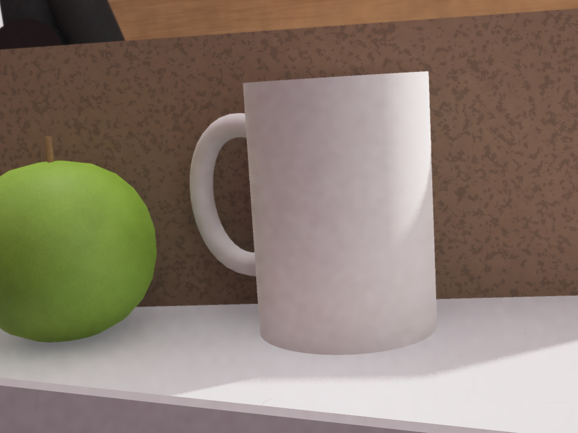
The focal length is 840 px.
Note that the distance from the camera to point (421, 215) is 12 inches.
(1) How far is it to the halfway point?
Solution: Going by the figure you gave, it's 6 inches.
